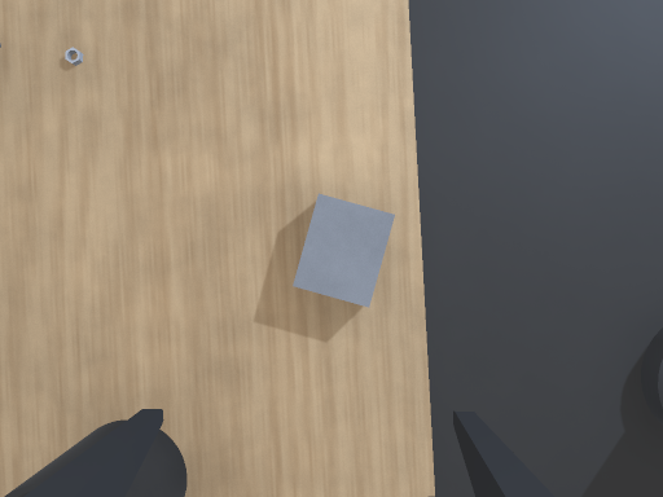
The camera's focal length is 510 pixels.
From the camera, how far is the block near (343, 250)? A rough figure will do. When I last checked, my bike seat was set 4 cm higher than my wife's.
approx. 32 cm
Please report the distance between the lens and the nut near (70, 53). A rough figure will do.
approx. 35 cm
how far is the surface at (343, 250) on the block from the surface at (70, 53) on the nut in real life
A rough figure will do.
approx. 23 cm
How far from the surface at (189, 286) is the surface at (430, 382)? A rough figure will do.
approx. 18 cm
